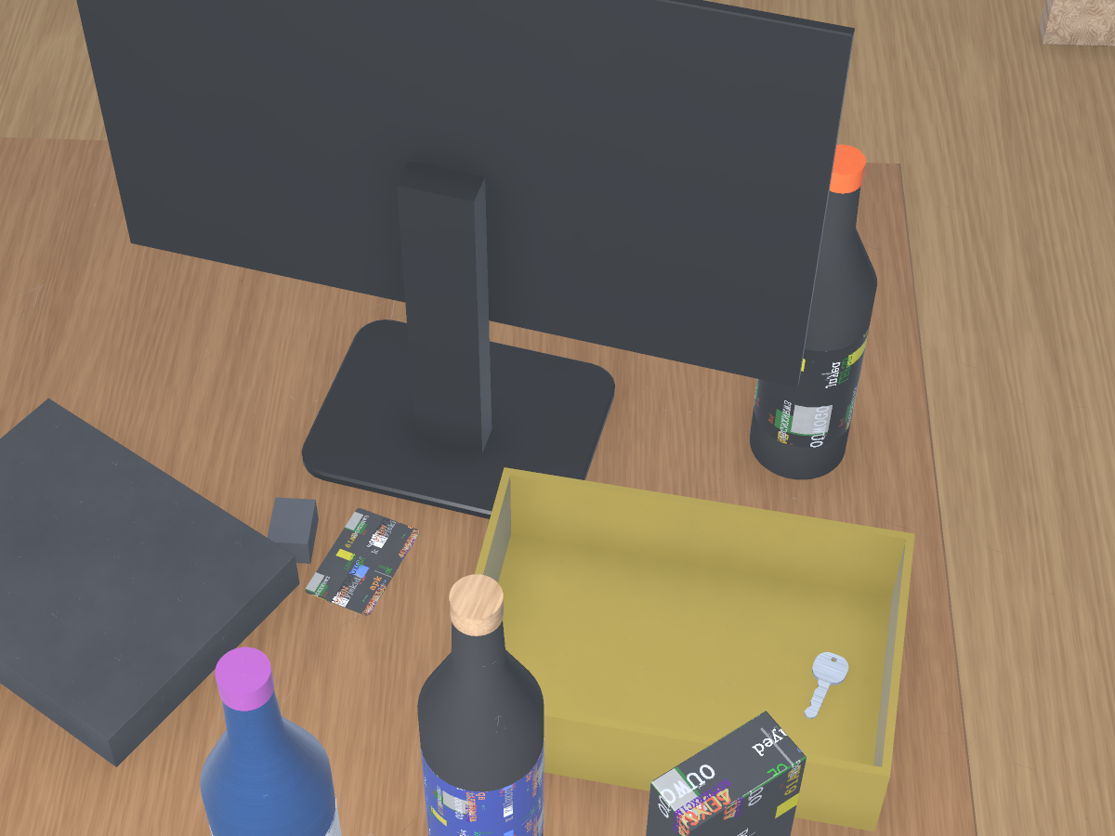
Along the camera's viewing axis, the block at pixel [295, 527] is 1.46 metres out.
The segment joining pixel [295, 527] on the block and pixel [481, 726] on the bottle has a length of 0.367 metres.
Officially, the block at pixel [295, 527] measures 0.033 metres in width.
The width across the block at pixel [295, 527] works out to 0.033 metres.
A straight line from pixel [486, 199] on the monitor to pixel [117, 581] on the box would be 0.361 metres long.
